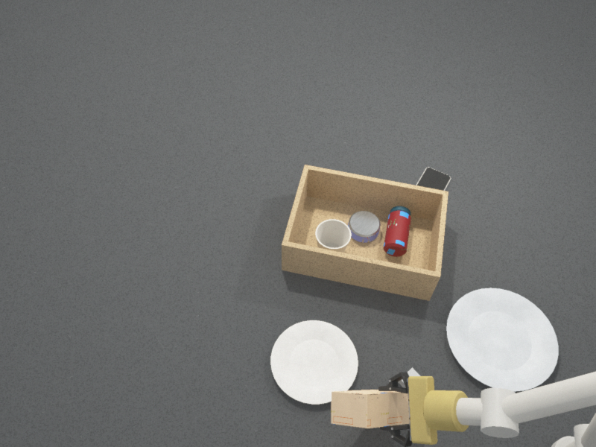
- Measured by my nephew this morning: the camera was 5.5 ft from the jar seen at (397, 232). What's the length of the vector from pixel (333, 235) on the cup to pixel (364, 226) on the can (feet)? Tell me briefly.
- Straight line: 0.3 ft.
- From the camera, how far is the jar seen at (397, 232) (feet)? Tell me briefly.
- 5.5 ft.
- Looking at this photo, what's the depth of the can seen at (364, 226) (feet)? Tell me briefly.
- The camera is 5.6 ft from the can seen at (364, 226).
